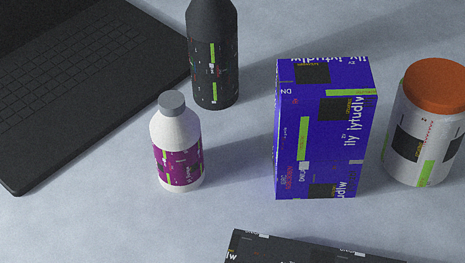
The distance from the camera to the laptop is 86.3 cm.
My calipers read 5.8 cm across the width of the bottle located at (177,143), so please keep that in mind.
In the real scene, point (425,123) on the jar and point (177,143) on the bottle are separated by 27.7 cm, point to point.
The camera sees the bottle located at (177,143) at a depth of 67.5 cm.
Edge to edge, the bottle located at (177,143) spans 5.8 cm.
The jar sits 65.6 cm from the camera.
